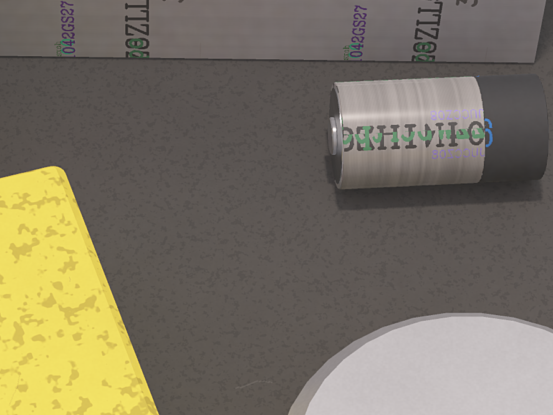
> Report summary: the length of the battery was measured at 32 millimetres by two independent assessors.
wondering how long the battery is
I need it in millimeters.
32
